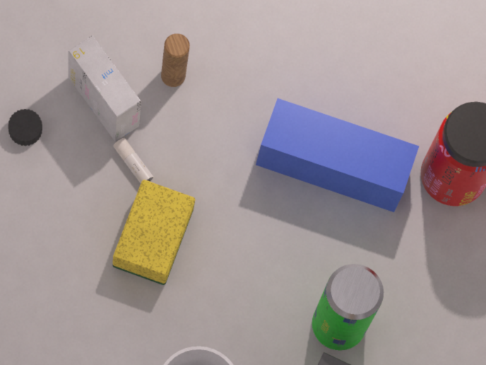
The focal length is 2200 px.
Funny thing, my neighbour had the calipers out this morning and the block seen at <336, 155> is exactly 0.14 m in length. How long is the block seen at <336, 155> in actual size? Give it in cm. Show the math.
True size ~ 14.0 cm, as given
So the length is 14.0 cm.
